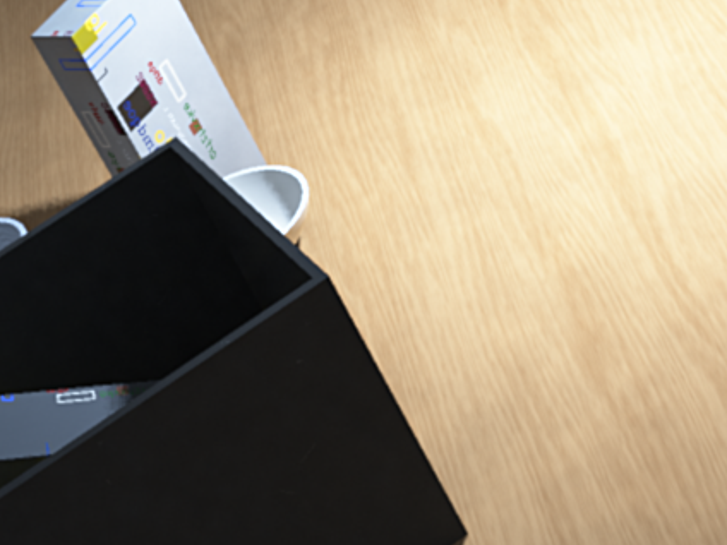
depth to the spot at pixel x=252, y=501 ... 109.3 centimetres
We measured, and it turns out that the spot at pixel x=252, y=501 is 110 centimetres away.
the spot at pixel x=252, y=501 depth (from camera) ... 110 centimetres
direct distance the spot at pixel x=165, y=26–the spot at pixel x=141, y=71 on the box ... 3.4 centimetres
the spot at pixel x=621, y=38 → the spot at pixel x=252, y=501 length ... 49.9 centimetres
